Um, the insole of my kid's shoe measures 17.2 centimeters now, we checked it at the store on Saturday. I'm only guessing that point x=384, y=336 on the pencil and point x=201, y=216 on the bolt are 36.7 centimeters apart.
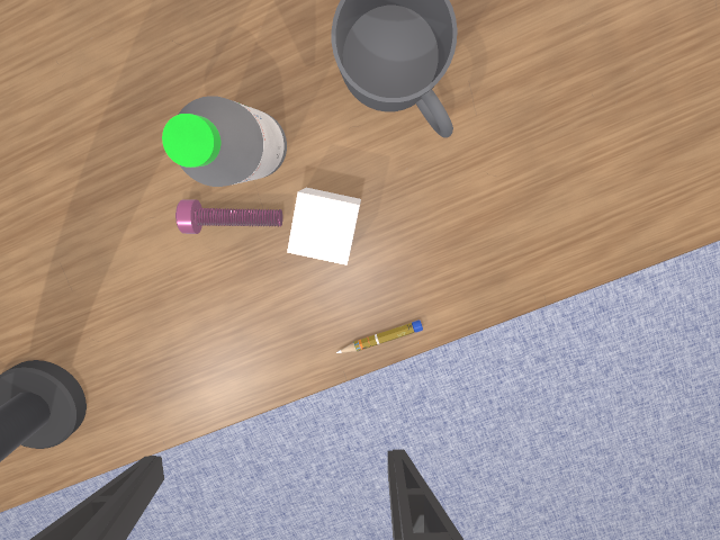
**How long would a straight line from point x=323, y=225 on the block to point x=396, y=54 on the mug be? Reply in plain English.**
roughly 15.7 centimeters

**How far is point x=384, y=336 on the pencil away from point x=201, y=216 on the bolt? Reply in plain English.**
approx 19.9 centimeters

